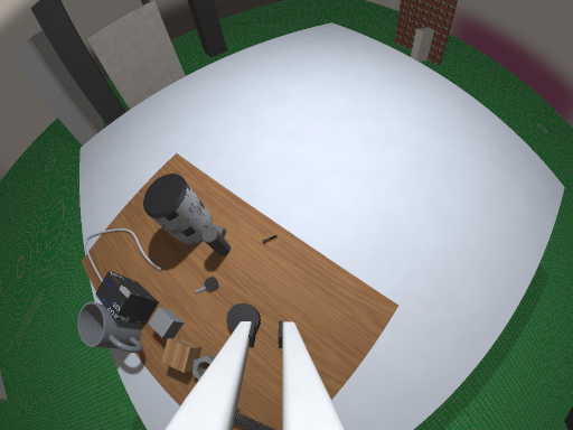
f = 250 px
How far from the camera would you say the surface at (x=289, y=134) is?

19.3 inches

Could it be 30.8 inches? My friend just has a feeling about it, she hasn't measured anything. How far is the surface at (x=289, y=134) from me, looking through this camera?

19.3 inches

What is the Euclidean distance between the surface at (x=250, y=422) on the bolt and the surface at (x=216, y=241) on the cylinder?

10.4 inches

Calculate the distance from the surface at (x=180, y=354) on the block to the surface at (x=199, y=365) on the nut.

1.4 inches

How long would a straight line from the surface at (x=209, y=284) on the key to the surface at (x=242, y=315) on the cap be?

2.9 inches

